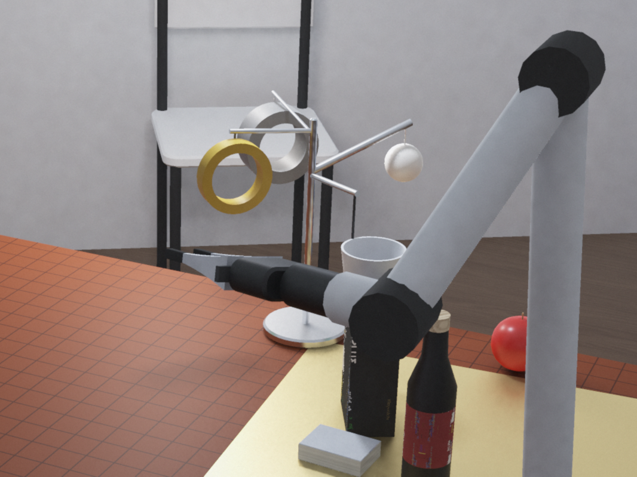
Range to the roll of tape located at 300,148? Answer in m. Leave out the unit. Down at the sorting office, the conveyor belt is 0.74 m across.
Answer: 2.3
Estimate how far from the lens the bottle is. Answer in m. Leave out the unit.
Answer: 1.79
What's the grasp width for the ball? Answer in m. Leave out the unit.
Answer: 0.05
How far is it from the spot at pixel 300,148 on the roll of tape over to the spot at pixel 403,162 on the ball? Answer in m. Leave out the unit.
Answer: 0.18
